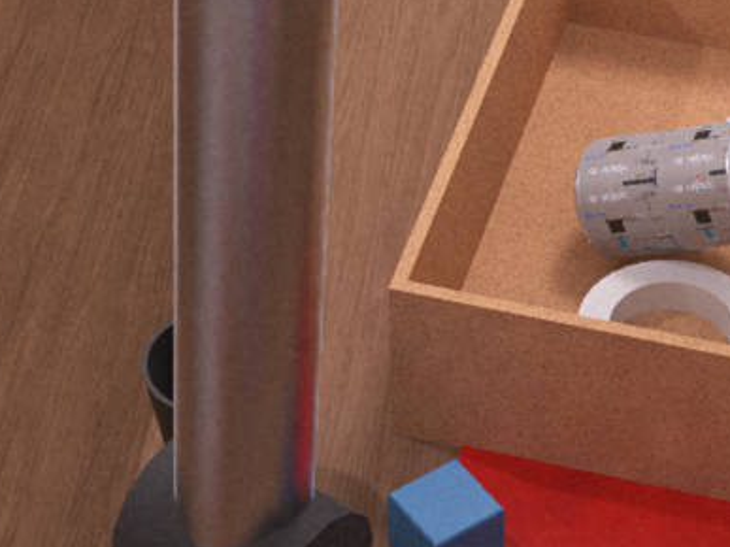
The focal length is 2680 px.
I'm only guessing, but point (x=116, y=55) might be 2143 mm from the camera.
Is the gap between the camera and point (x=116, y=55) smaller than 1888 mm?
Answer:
Nope
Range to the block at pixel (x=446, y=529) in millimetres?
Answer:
1458 mm
